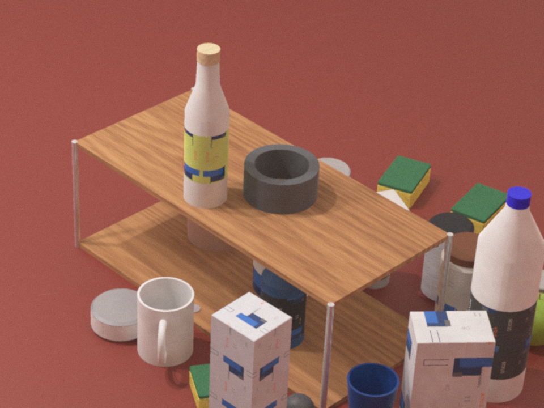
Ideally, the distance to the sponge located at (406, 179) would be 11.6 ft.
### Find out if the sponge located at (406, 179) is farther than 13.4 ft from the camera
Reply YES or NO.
NO

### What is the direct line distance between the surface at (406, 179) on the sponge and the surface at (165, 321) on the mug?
~1.9 ft

